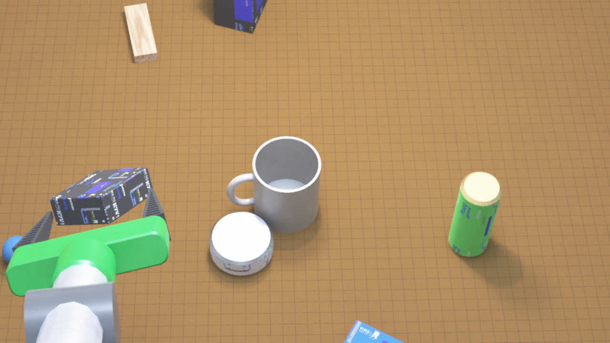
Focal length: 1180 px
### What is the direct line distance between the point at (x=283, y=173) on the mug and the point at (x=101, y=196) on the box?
524 millimetres

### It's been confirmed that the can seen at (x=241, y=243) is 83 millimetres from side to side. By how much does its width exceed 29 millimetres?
54 millimetres

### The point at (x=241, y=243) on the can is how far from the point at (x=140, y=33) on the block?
415 millimetres

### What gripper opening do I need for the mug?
107 millimetres

